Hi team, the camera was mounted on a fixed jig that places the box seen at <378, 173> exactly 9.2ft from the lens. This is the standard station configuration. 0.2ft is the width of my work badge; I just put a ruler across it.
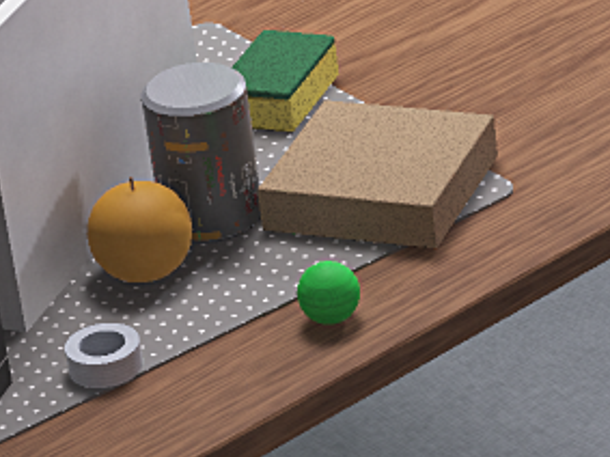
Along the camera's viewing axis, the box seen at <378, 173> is 9.2ft out.
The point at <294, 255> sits 9.1ft from the camera.
